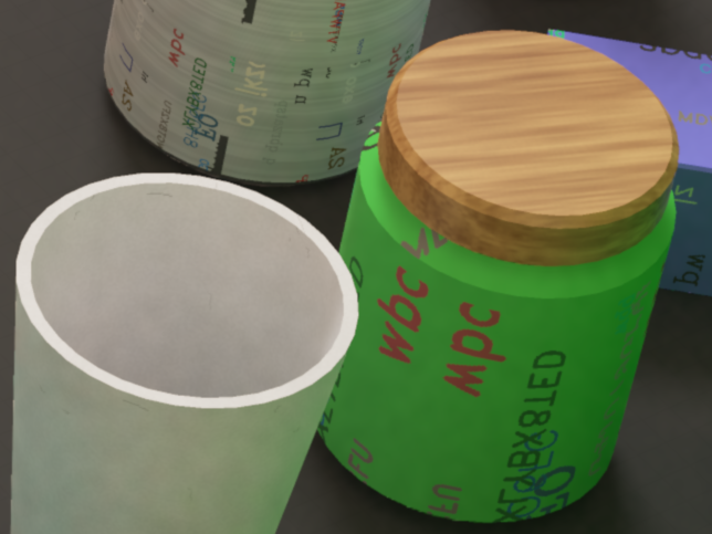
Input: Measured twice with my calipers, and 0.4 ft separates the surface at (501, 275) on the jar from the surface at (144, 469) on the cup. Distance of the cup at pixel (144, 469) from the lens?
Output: 5 ft.
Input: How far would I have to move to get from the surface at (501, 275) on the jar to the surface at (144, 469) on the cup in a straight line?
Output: 0.4 ft.
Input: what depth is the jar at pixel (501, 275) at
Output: 5.2 ft.
